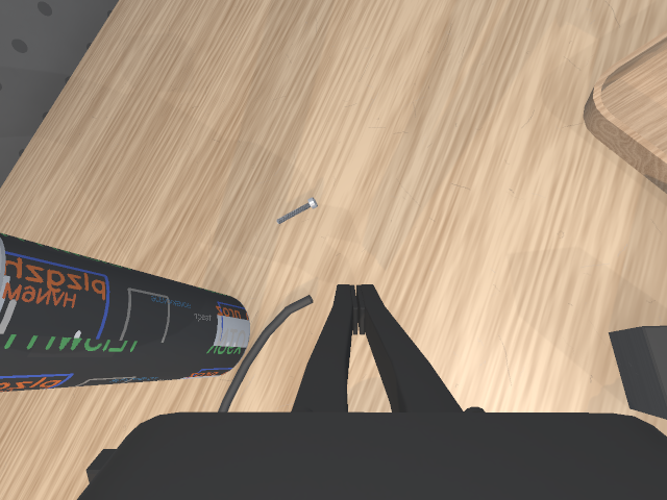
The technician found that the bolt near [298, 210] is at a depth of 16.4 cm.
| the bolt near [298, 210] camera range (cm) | 16.4 |
